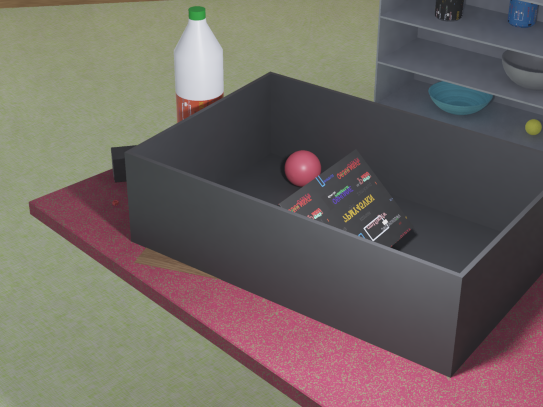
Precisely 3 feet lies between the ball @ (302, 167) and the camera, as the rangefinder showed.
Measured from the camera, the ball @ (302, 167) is 3 feet away.
